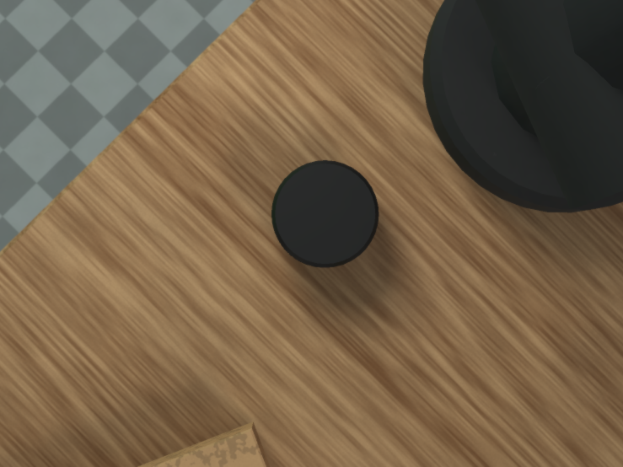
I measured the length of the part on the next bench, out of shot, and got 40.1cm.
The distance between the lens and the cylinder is 51.3cm.
